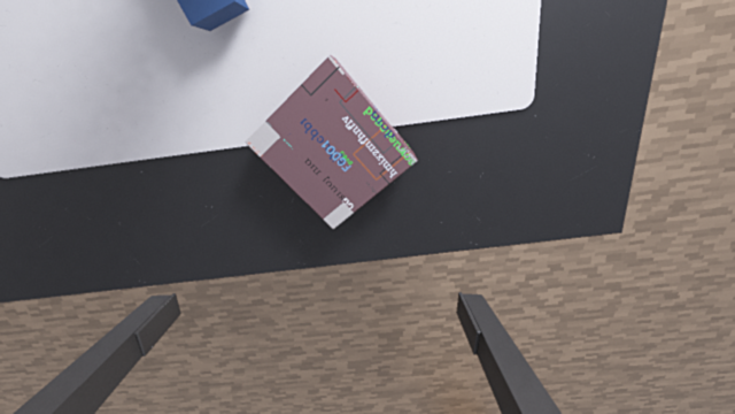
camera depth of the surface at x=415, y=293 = 147 cm
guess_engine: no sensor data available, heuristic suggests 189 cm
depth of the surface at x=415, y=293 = 147 cm
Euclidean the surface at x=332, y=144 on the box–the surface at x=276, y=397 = 194 cm
